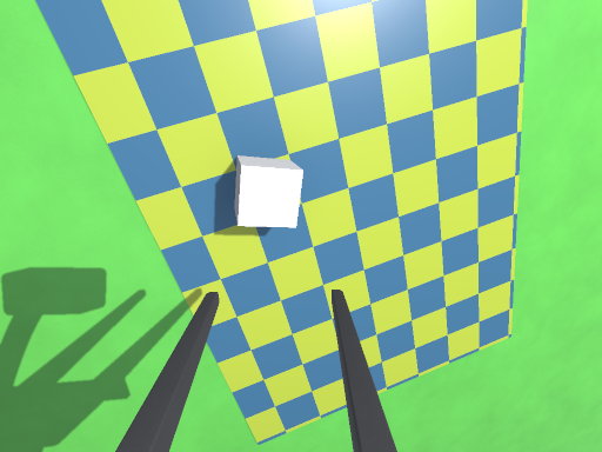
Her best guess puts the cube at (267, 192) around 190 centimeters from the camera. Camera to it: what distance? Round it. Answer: About 20 centimeters.
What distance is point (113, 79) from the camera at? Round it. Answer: About 19 centimeters.
